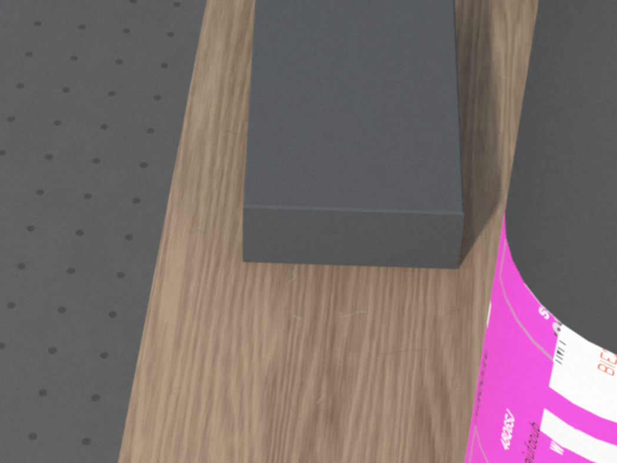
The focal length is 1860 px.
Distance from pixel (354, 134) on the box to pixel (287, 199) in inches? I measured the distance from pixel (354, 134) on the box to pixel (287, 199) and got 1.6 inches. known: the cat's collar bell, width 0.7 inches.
1.6
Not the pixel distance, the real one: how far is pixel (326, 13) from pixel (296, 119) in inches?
2.3
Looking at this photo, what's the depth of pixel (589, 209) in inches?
17.1
